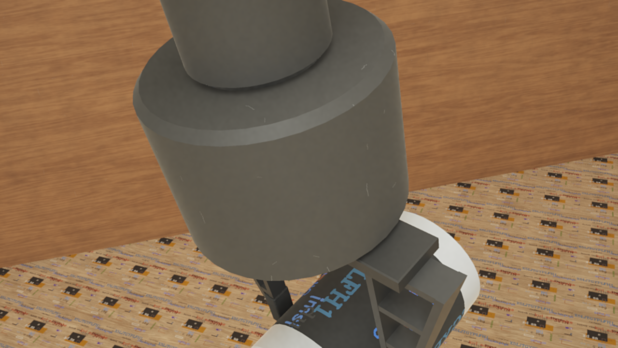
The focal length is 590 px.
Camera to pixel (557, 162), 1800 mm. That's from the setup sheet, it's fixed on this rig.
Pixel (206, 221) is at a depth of 145 mm.
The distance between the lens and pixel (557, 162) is 1800 mm.
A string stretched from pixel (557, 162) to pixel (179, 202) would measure 1828 mm.
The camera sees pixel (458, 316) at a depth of 238 mm.
